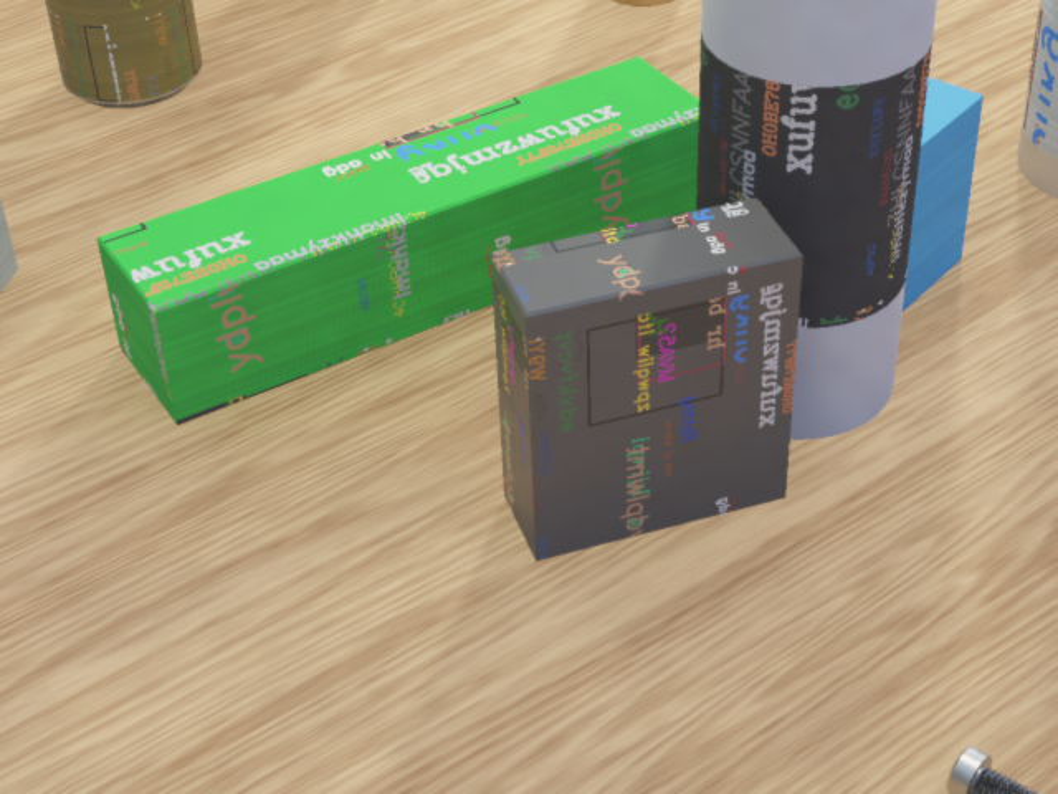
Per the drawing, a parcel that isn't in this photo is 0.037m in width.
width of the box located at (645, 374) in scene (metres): 0.079
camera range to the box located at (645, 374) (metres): 0.474
